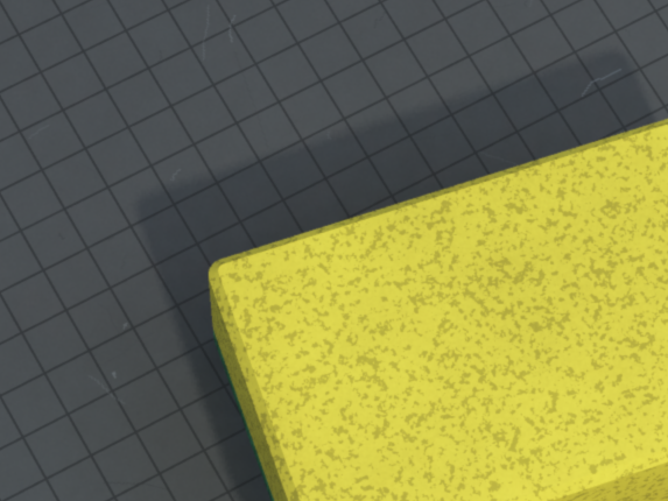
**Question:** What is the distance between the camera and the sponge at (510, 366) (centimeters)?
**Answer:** 65.2

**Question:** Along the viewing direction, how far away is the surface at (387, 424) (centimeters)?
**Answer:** 64.7

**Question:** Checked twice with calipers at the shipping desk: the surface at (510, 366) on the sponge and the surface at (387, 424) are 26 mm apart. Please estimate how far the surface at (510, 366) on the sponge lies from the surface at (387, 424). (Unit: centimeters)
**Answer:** 2.6

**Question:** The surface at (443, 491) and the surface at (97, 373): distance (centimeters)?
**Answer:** 8.5

